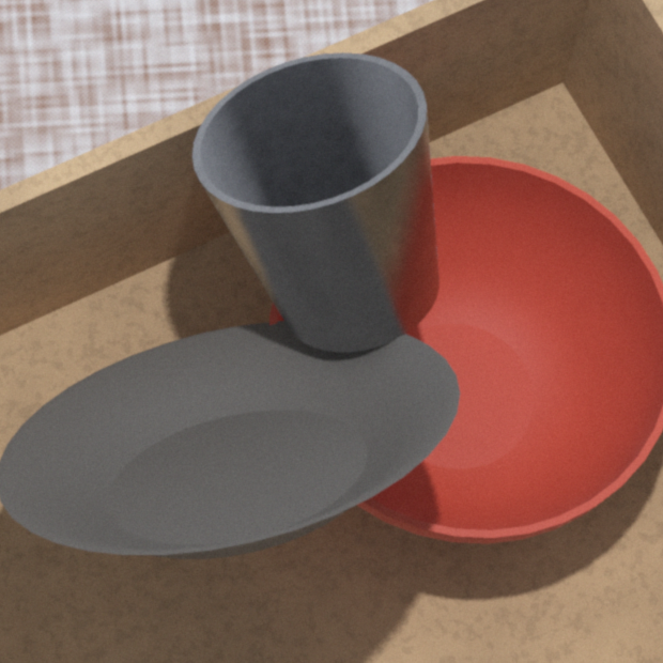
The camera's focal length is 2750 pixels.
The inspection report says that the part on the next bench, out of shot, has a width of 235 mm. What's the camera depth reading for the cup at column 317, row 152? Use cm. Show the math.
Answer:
True span ~ 7.9 cm
Opposite edges: (218, 211), (432, 195)
Span in pixels = sqrt((432 - 218)**2 + (211 - 195)**2) = 215 px
Depth = focal length * true span / span in pixels = 2750 * 7.9 / 215 = 101.0 cm
